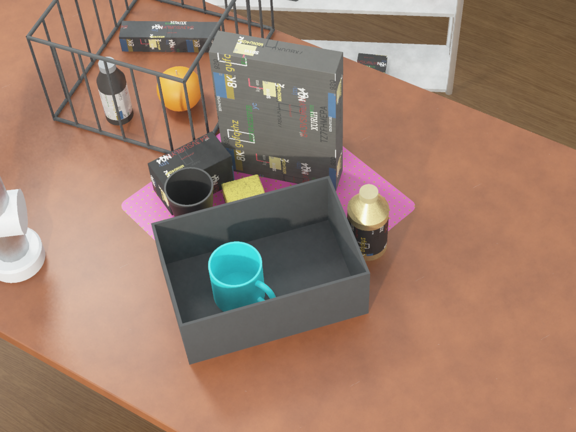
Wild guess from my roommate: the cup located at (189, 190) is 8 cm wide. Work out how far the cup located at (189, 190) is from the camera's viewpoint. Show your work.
Real span ~ 8.1 cm
Opposite edges: (166, 195), (212, 183)
Apparent span = sqrt((212 - 166)**2 + (195 - 183)**2) = 48 px
Focal length ~ 1080 px
Depth = focal length * real span / apparent span = 1080 * 8.1 / 48 = 182.2 cm
